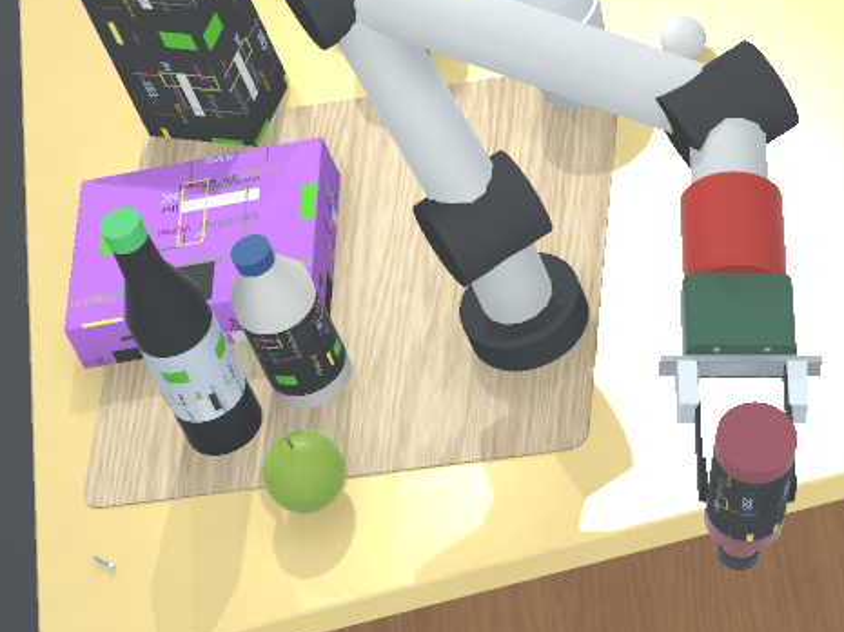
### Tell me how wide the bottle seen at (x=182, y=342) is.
0.2 ft

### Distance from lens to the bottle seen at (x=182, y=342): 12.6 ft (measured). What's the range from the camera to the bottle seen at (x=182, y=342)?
12.6 ft

